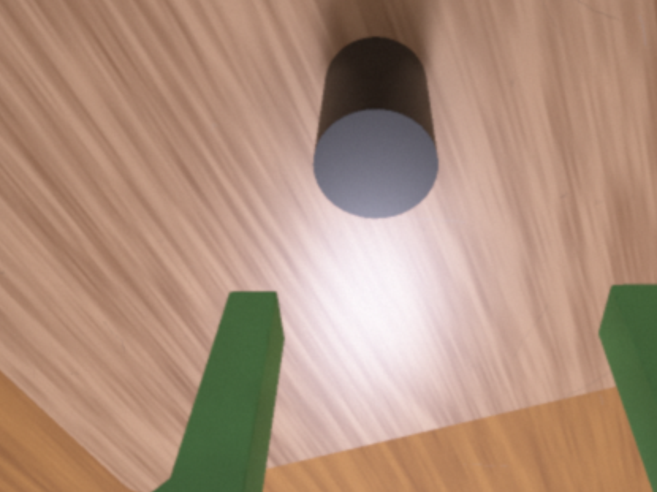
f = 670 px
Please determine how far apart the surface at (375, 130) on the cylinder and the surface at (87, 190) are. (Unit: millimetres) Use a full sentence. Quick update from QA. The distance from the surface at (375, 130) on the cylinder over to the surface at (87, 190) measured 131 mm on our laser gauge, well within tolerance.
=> Going straight from the surface at (375, 130) on the cylinder to the surface at (87, 190) covers 131 mm.
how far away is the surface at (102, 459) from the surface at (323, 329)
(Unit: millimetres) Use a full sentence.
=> Measured in 3D, the distance from the surface at (323, 329) to the surface at (102, 459) is 156 mm.
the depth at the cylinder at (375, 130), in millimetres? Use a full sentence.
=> The depth of the cylinder at (375, 130) is 179 mm.
